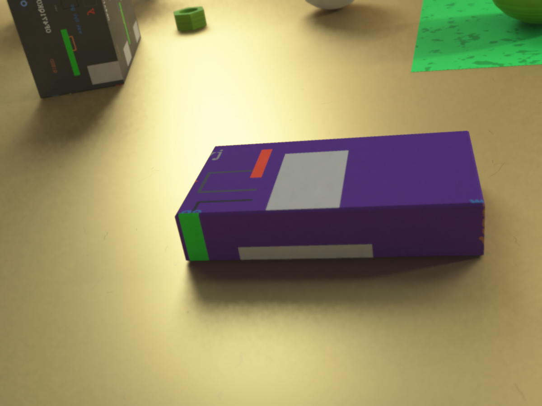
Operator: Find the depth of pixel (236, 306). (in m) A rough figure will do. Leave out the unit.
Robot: 0.2
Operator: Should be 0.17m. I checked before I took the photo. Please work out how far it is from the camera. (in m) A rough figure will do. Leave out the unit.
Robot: 0.17
